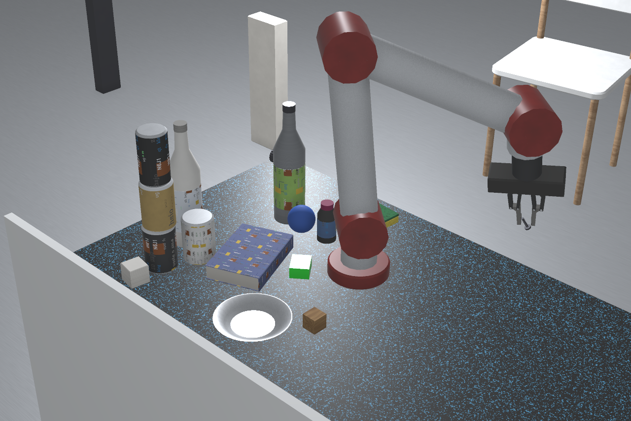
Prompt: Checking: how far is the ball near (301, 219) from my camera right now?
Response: Approximately 224 centimeters

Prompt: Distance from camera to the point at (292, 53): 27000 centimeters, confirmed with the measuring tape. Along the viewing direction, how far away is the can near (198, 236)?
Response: Approximately 211 centimeters

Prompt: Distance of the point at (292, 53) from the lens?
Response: I think there's been a mix-up: it looks like 489 centimeters, not 27000 centimeters.

